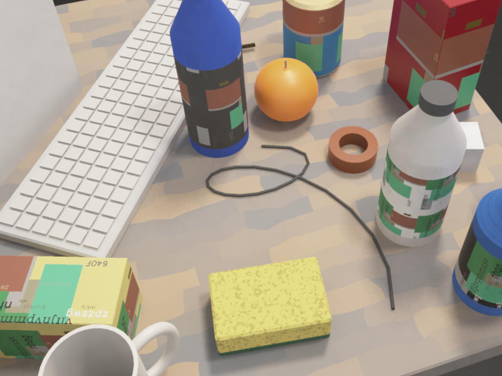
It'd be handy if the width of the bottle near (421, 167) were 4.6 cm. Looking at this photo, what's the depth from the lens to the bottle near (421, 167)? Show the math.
Actual size ~ 6.4 cm
Edges: (386, 152), (457, 173)
Size in pixels = sqrt((457 - 386)**2 + (173 - 152)**2) = 74 px
Focal length ~ 620 px
Distance = focal length * actual size / size in pixels = 620 * 6.4 / 74 = 53.6 cm
